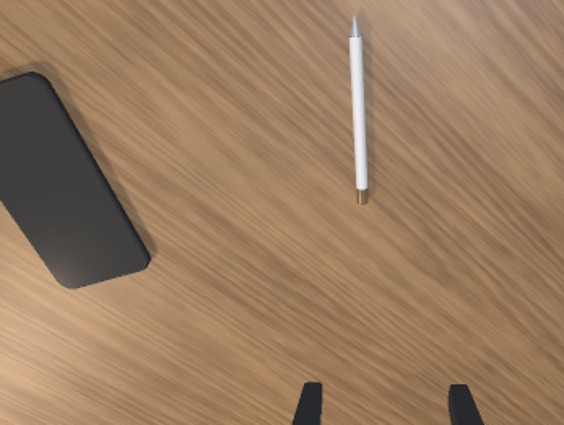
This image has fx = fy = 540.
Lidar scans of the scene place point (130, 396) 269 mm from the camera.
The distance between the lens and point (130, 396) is 269 mm.
